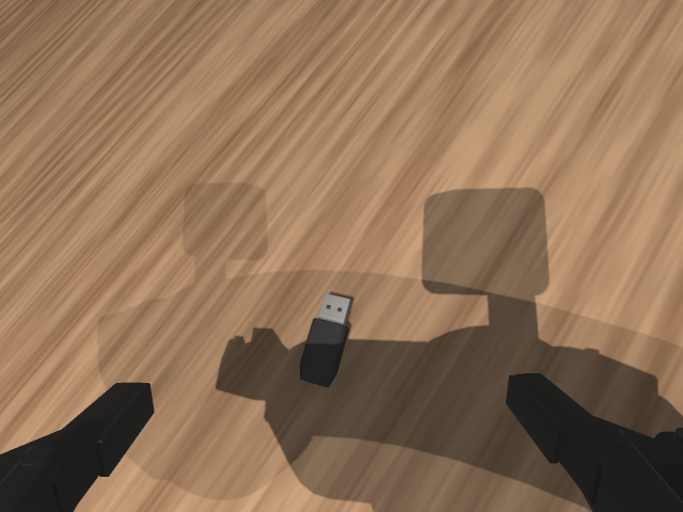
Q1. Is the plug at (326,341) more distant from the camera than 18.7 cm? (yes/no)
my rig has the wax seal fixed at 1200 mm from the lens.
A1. no

